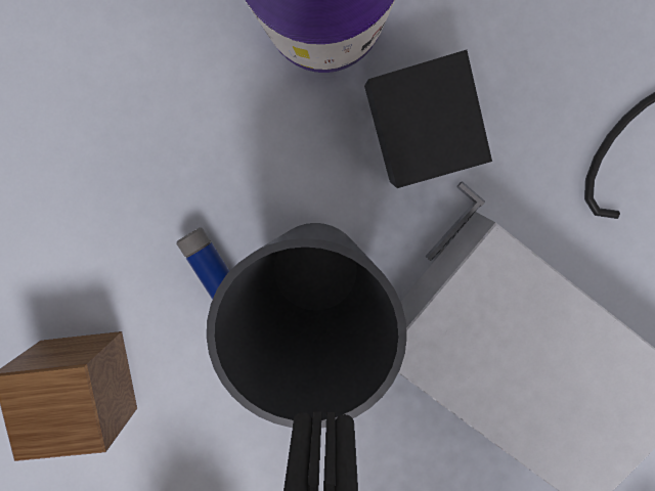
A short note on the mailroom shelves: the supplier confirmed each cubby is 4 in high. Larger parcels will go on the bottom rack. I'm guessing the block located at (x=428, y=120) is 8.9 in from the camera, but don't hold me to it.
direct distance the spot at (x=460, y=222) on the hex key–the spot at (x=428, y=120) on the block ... 2.5 in.
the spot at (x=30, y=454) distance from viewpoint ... 10.5 in.
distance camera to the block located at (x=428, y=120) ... 9.7 in.
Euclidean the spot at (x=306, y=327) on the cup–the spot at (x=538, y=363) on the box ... 4.4 in.
